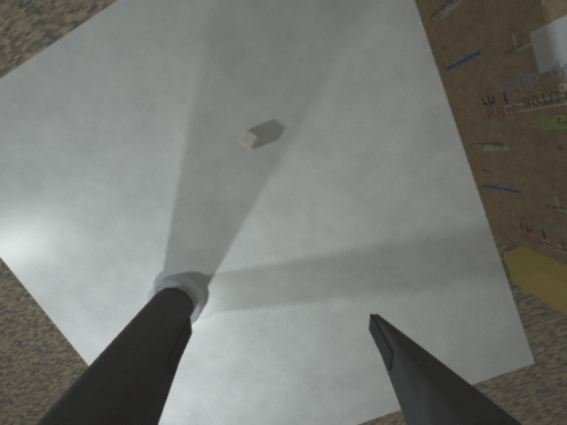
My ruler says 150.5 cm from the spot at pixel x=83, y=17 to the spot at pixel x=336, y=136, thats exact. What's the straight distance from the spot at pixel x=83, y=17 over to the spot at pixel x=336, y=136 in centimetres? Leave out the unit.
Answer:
150.5
